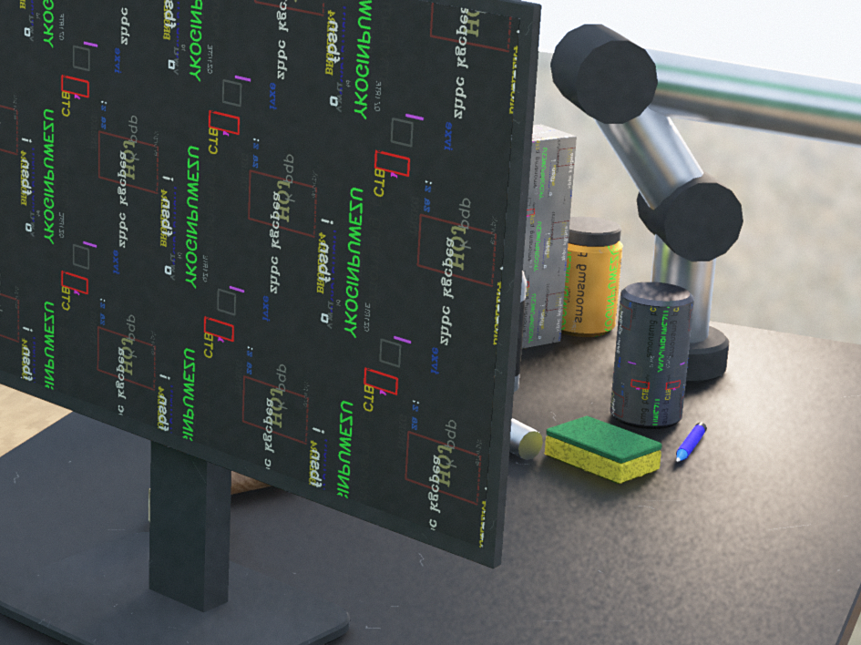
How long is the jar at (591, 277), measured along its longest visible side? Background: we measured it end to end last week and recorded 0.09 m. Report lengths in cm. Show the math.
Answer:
Physical size = 9.0 cm, as given
Answer: 9.0 cm
